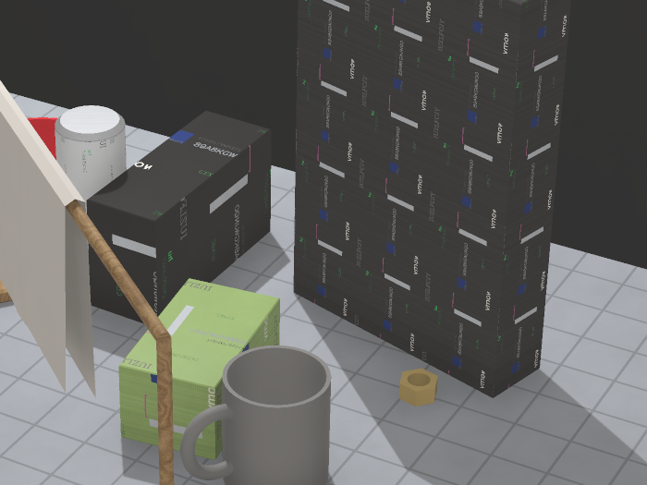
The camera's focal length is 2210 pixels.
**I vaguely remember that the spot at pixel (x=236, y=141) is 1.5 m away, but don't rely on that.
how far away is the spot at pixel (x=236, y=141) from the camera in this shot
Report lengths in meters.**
approximately 1.72 m

